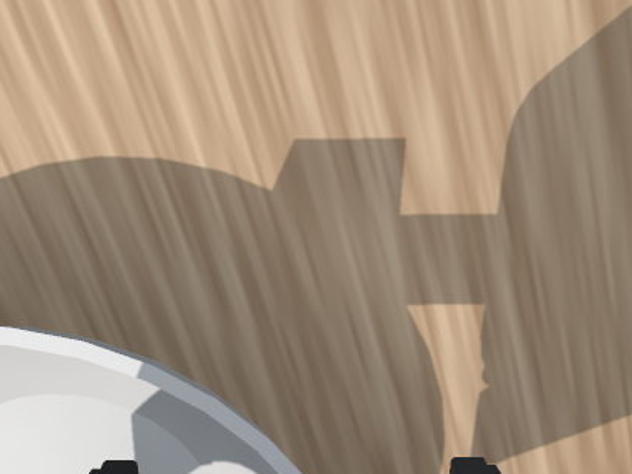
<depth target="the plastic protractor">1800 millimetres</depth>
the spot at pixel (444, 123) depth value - 120 millimetres
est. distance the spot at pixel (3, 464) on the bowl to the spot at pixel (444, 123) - 118 millimetres
